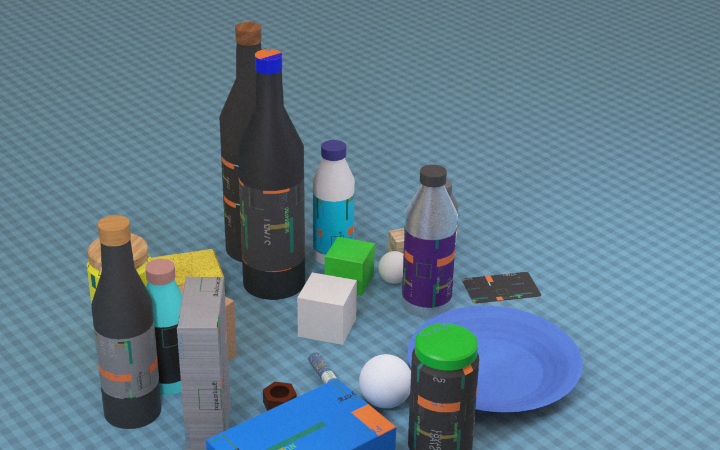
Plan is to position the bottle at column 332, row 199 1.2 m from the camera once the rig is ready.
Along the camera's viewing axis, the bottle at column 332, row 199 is 1.51 m out.
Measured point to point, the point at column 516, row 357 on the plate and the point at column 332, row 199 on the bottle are 0.3 m apart.
